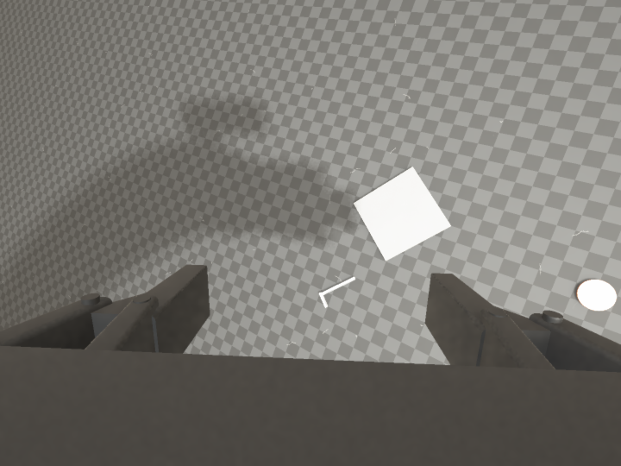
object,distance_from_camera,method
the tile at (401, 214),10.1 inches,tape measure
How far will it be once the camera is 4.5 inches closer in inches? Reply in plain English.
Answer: That would be 5.6 inches.
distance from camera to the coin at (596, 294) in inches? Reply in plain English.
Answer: The z-distance from the camera to the coin at (596, 294) is 8 inches.
